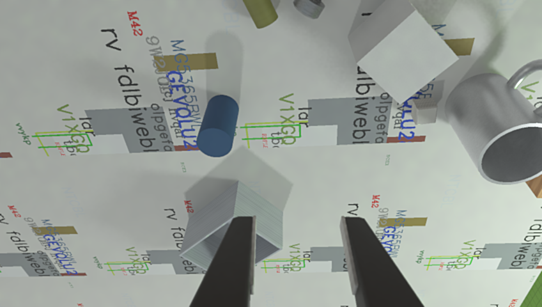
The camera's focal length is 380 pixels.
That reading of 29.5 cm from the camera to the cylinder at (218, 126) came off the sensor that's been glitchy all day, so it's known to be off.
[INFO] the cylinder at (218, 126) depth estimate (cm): 34.3
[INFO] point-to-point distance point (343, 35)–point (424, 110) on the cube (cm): 10.8
